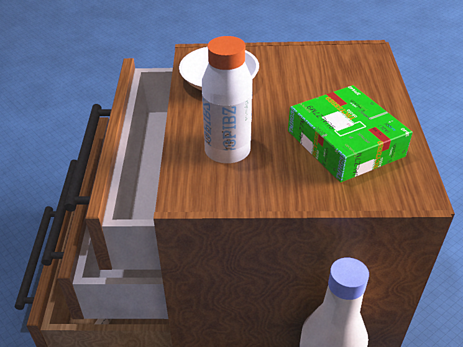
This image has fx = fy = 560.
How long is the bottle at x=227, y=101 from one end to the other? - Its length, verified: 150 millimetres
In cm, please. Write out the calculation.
True size ≈ 15.0 cm (your figure)
No estimate is needed, so the answer is 15.0 cm.
